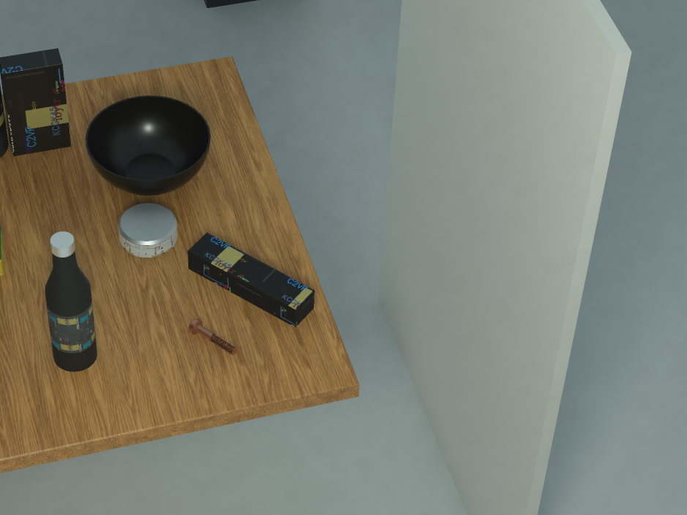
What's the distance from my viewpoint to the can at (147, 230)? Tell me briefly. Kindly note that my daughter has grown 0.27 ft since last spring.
Depth: 8.4 ft.
